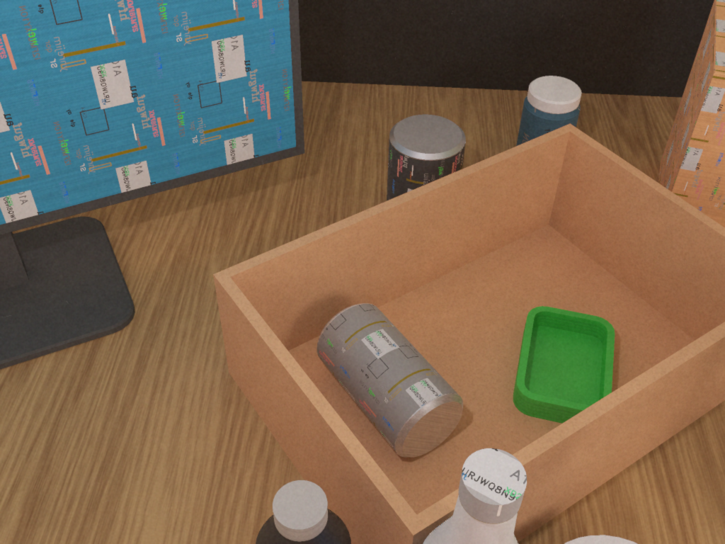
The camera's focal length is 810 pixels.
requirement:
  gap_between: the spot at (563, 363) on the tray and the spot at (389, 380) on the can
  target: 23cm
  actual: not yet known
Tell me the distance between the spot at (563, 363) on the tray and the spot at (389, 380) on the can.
18.1cm.

